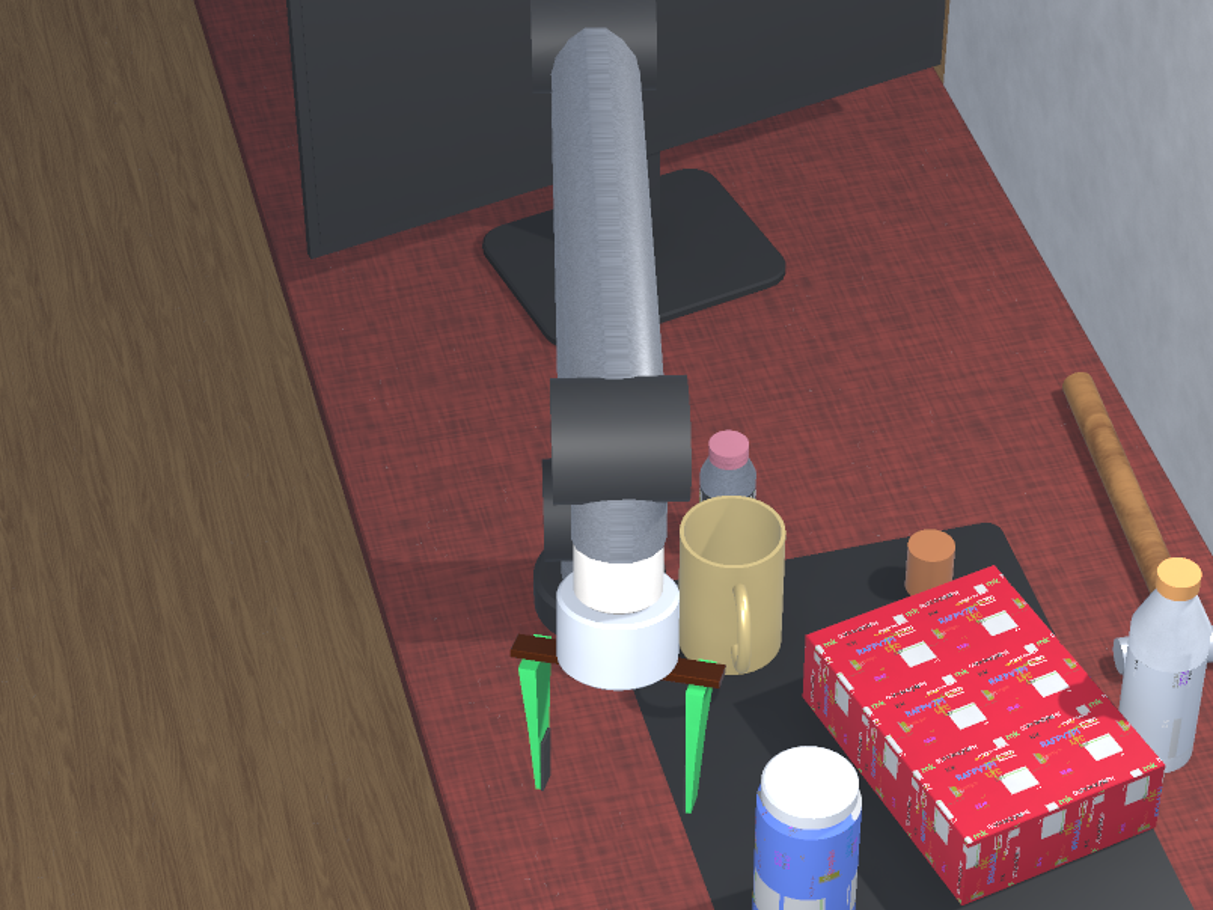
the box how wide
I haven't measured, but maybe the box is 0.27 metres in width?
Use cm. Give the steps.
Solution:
Distance from the camera ≈ 241.4 cm
Edges: (888, 605), (1079, 856)
Apparent span = √((1079 - 888)² + (856 - 605)²) = 315 px
Focal length ≈ 3410 px
Physical span = distance from the camera × apparent span / focal length = 241.4 × 315 / 3410 = 22.3 cm
